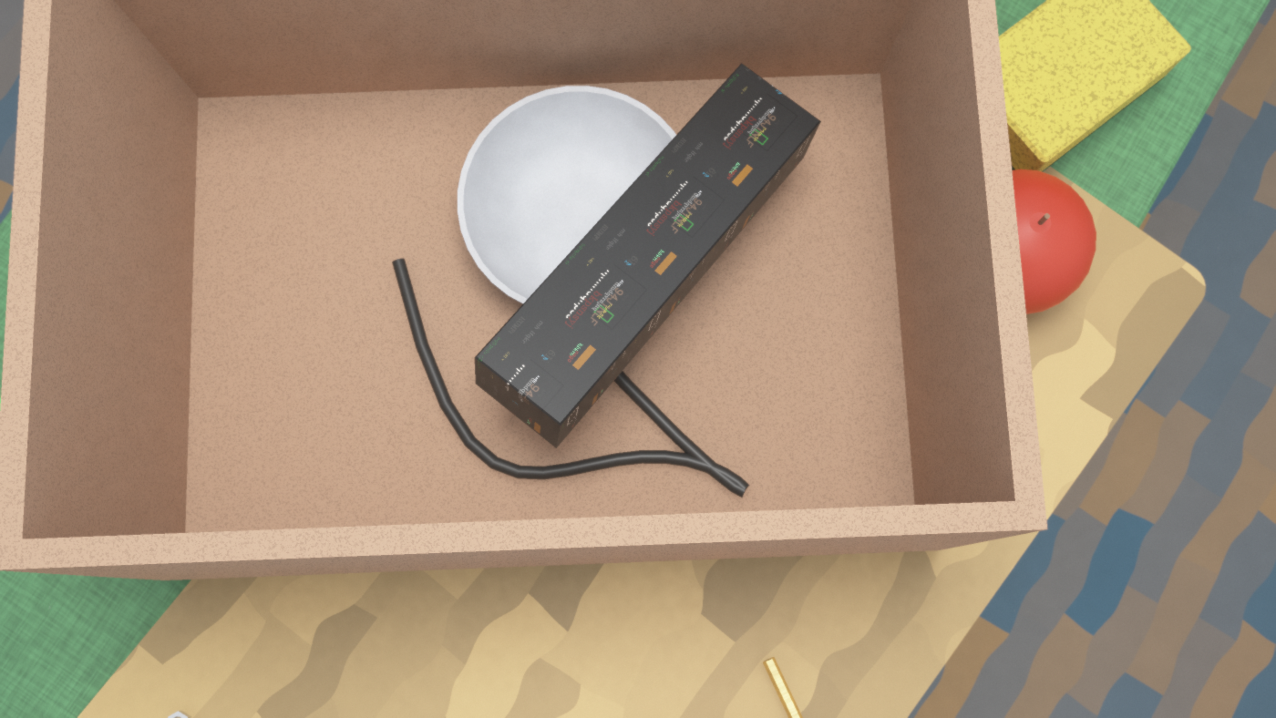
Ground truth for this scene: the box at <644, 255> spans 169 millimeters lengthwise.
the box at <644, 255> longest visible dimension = 169 millimeters
